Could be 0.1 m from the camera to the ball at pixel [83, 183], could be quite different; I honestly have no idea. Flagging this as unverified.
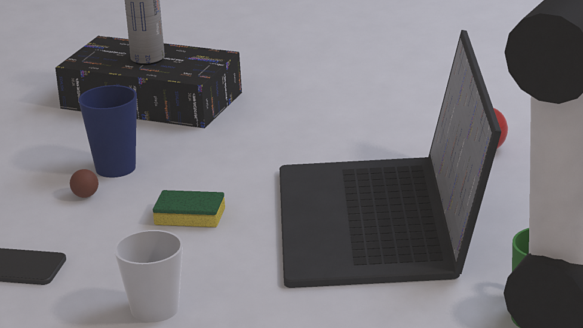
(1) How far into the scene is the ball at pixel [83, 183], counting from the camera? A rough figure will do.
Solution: approximately 2.1 m
